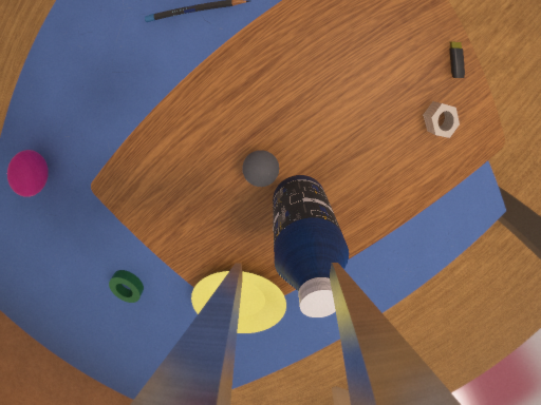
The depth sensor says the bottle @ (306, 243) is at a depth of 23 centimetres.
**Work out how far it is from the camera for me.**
Depth: 23 centimetres.

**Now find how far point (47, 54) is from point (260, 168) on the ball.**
37 centimetres

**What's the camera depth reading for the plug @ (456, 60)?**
That's 26 centimetres.

